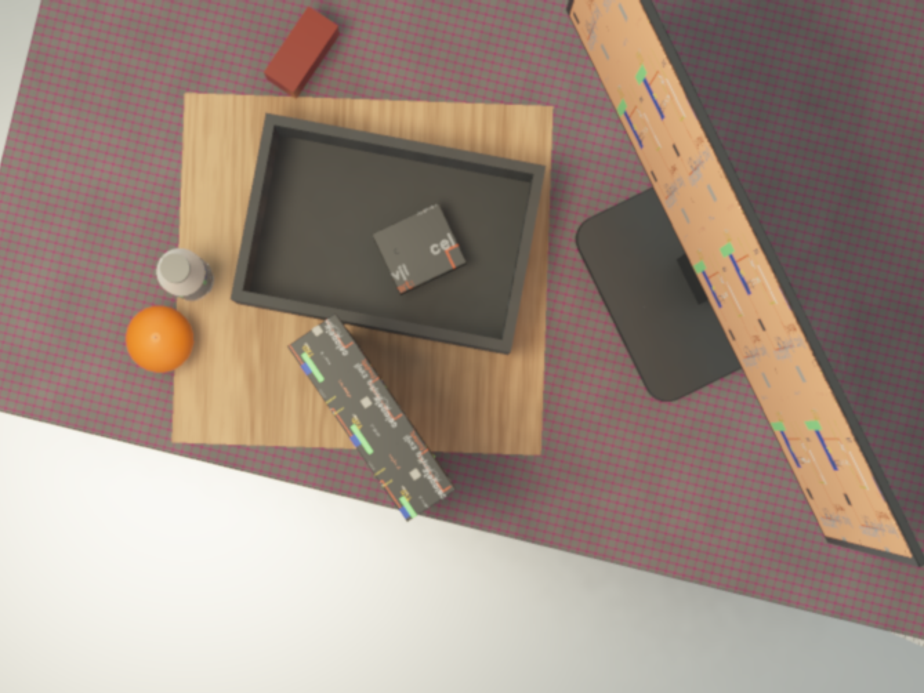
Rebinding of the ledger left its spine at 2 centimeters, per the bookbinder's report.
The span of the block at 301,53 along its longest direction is 9 centimeters.
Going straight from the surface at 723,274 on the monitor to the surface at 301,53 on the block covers 55 centimeters.
